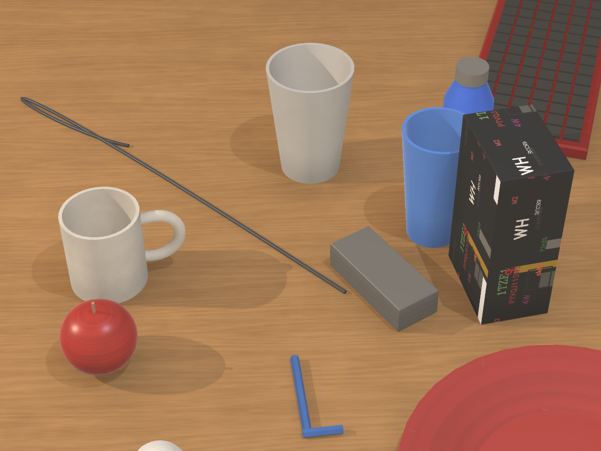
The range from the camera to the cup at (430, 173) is 998mm.
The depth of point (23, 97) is 1236mm.
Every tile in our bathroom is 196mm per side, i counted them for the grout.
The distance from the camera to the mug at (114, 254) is 978mm.
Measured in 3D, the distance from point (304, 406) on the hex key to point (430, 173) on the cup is 227mm.
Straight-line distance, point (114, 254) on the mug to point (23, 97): 332mm.
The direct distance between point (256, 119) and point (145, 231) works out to 195mm.
